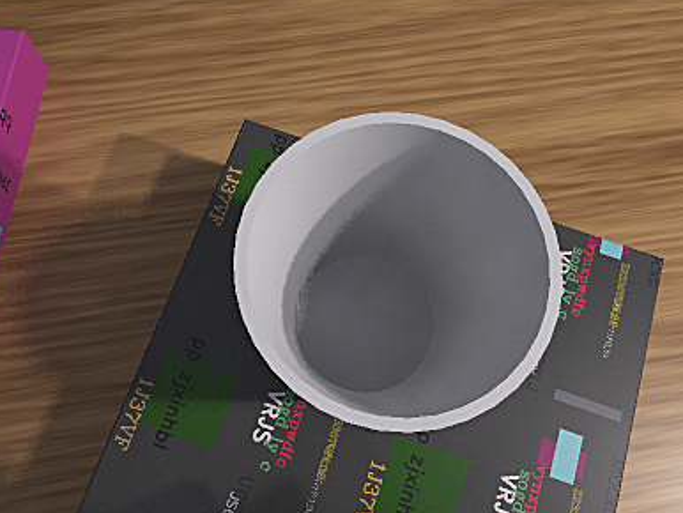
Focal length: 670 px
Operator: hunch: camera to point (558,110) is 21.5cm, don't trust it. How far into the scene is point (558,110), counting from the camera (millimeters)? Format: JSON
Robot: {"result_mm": 333}
